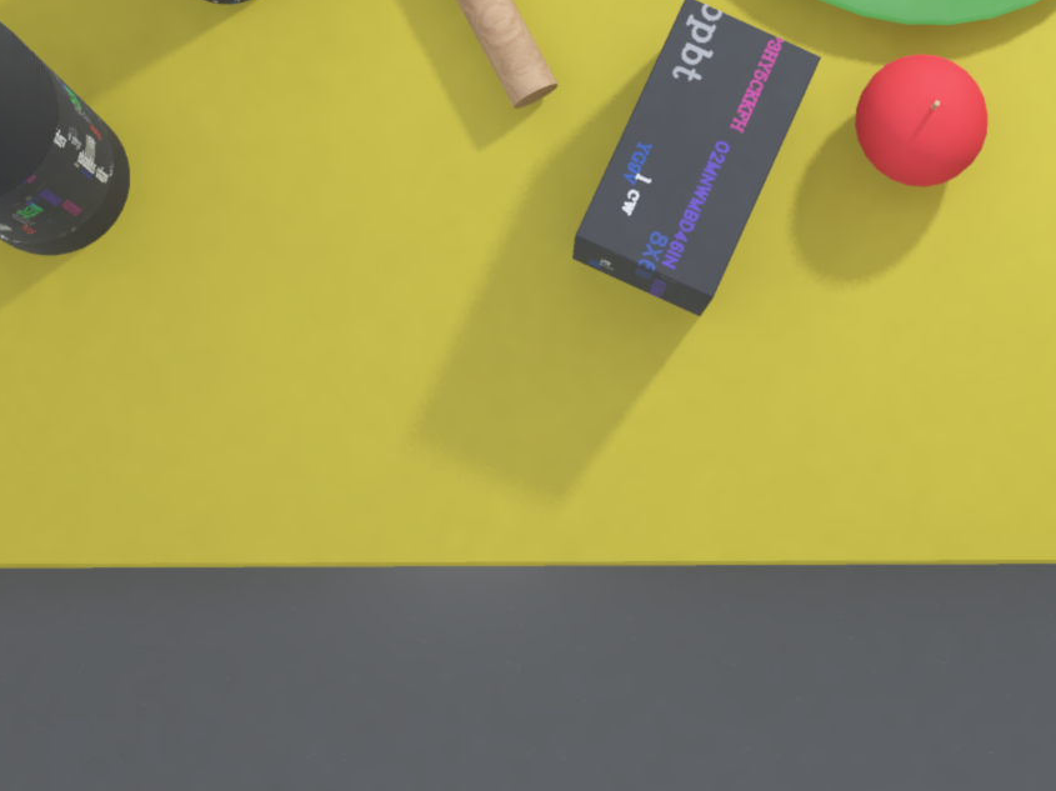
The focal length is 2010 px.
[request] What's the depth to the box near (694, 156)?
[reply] ~941 millimeters.
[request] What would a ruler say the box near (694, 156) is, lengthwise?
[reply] ~137 millimeters.
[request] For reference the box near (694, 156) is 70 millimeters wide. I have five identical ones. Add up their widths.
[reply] 350 millimeters.
